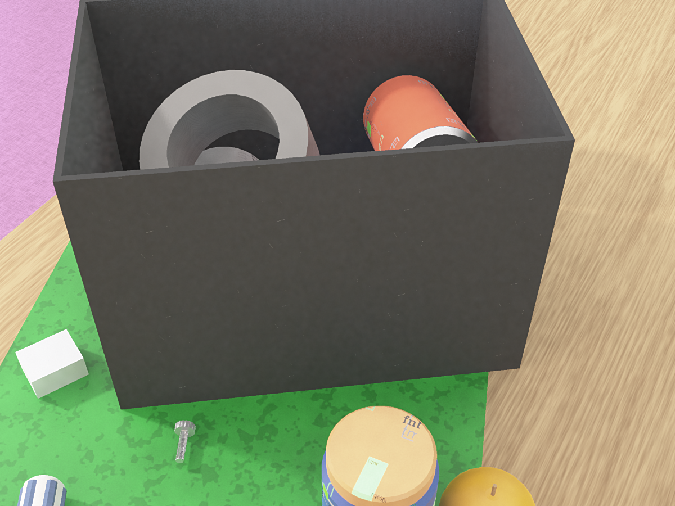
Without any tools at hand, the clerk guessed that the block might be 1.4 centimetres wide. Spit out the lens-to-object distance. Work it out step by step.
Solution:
Actual span ~ 4.0 cm
Opposite edges: (26, 375), (78, 350)
Apparent span = sqrt((78 - 26)**2 + (375 - 350)**2) = 58 px
Focal length ~ 890 px
Depth = focal length * actual span / apparent span = 890 * 4.0 / 58 = 61.4 cm
